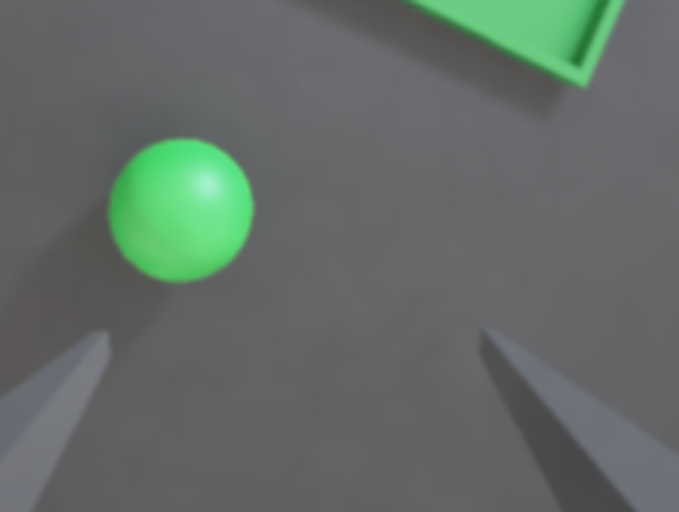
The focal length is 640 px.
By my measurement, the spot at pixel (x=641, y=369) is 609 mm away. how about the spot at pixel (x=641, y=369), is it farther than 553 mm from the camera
Yes.

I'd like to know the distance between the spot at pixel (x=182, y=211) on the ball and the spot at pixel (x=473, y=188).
244 mm.

